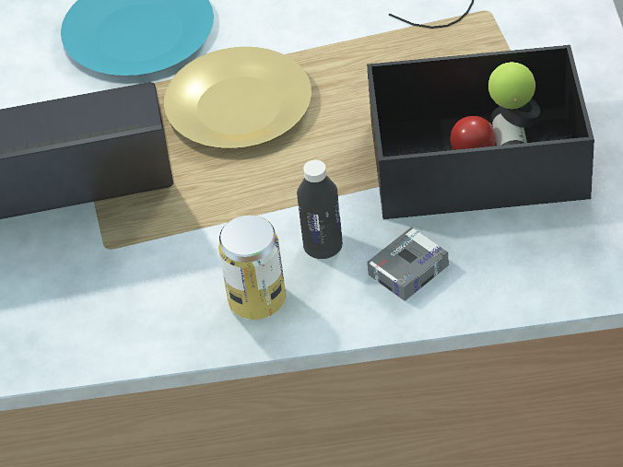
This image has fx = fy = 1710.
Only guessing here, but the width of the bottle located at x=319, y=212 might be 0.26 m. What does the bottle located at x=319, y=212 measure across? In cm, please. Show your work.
Distance from the camera: about 233.2 cm
Endpoints: (298, 211), (339, 207)
Apparent size = sqrt((339 - 298)^2 + (211 - 207)^2) = 41 px
Real size = distance from the camera * apparent size / focal length = 233.2 * 41 / 1710 = 5.6 cm
